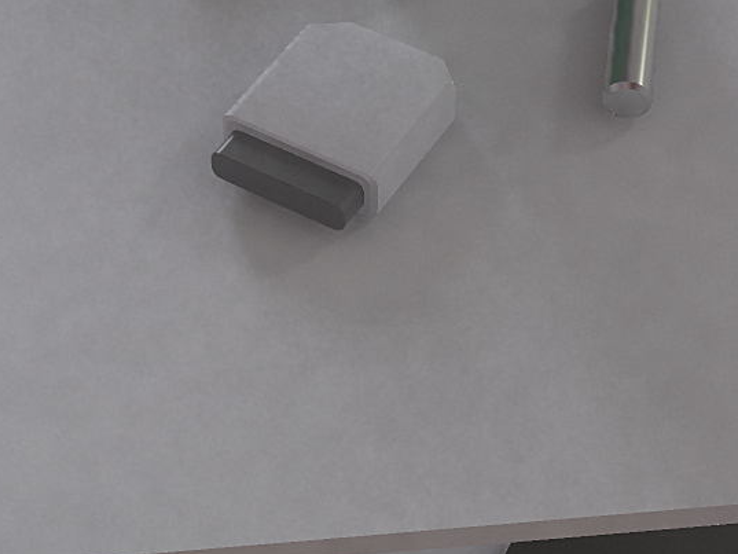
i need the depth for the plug 41 cm
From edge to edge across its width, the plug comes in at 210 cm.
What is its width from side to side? It looks closer to 3.4 cm, so I'd double-check that 210 cm.
